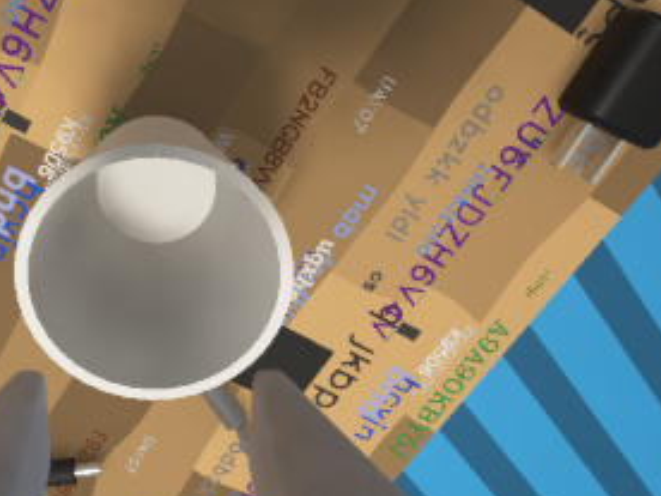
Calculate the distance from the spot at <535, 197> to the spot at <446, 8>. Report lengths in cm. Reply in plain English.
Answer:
They're about 7.3 centimeters apart.
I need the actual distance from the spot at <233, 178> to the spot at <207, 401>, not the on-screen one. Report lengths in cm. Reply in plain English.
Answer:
approx 12.9 centimeters
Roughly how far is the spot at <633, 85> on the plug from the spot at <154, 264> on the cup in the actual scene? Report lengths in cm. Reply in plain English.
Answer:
About 15.1 centimeters apart.
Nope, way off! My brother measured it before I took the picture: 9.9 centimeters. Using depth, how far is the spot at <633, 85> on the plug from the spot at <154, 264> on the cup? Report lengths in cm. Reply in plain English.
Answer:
The answer is 9.9 centimeters.
